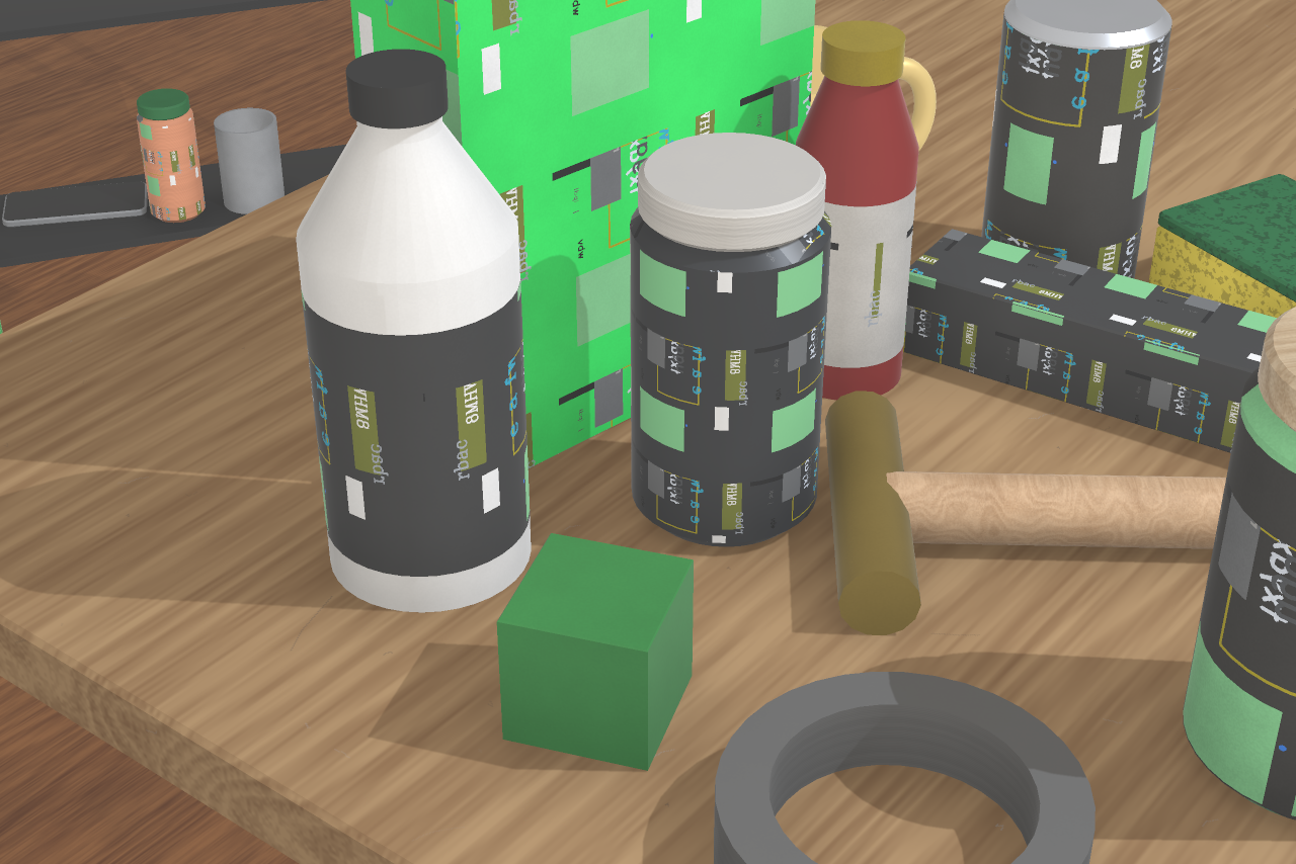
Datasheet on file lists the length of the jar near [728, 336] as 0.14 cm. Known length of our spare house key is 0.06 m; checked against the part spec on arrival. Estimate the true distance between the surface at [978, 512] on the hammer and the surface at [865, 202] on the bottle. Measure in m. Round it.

Straight line: 0.13 m.

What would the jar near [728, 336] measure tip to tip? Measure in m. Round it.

0.14 cm can't be right. It looks like about 0.14 m.

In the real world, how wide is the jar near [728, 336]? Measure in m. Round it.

Maybe 0.06 m.

